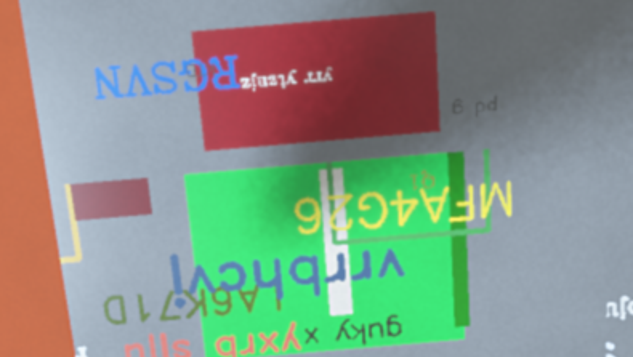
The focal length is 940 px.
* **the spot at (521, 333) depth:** 16.6 cm.
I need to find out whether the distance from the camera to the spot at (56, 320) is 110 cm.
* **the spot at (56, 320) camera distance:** 17.5 cm.
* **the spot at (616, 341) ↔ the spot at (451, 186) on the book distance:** 4.2 cm.
